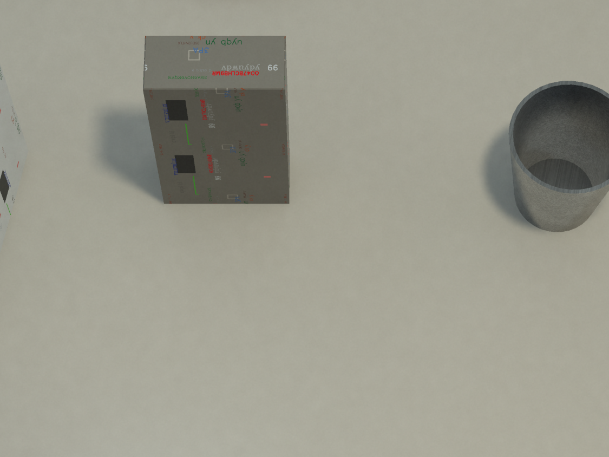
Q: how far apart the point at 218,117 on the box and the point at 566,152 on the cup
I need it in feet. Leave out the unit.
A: 0.9
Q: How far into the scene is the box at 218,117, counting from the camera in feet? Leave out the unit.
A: 4.3
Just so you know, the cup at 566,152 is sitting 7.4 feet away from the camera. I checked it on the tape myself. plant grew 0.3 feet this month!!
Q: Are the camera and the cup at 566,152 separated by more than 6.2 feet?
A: yes
